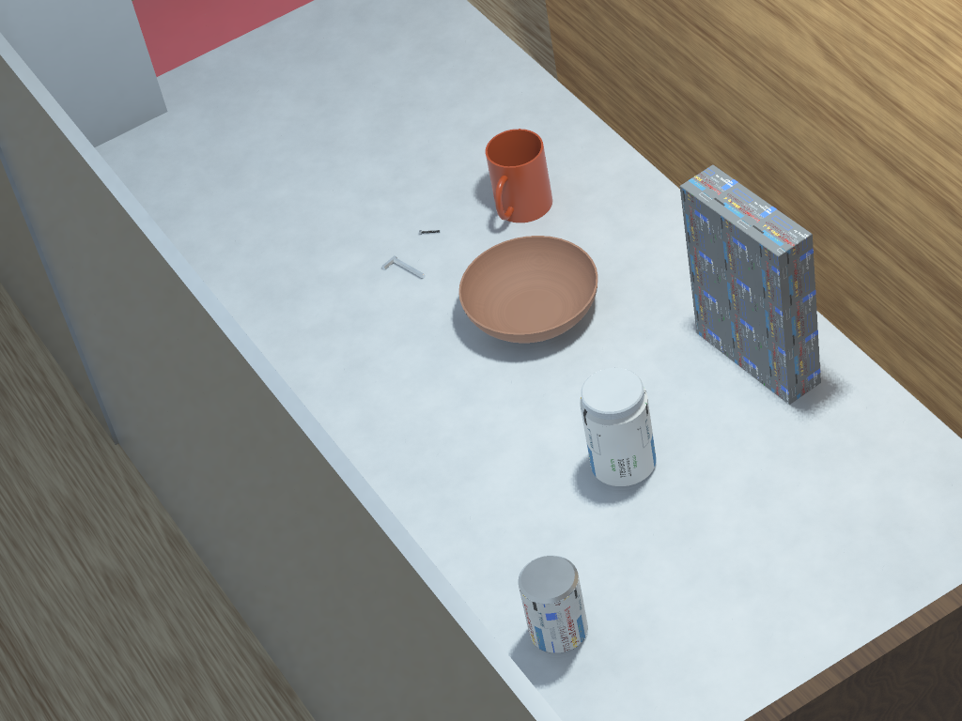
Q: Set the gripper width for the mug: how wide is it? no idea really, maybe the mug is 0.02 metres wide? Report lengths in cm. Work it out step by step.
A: Depth ≈ 328.1 cm
Edges: (491, 181), (547, 170)
Apparent size = √((547 − 491)² + (181 − 170)²) = 57 px
Focal length ≈ 2240 px
Physical size = depth × apparent size ÷ focal length = 328.1 × 57 ÷ 2240 = 8.3 cm
